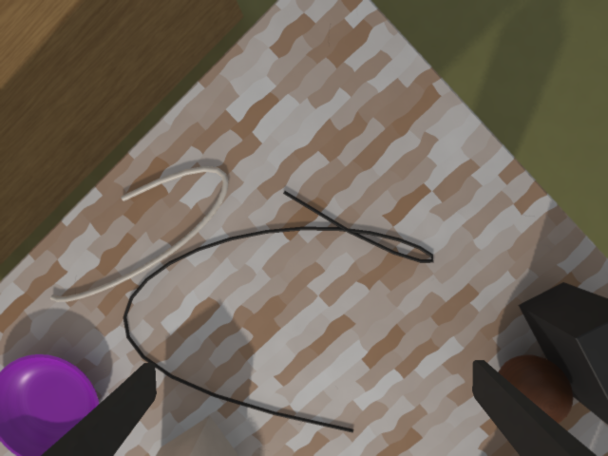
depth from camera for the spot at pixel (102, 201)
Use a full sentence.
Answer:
The depth of the spot at pixel (102, 201) is 0.381 m.
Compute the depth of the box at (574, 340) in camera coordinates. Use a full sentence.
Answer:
The range from the camera to the box at (574, 340) is 0.292 m.
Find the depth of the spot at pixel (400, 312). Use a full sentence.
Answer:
Along the camera's viewing axis, the spot at pixel (400, 312) is 0.378 m out.
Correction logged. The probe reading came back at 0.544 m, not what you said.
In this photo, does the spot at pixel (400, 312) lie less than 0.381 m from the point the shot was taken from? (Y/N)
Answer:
N
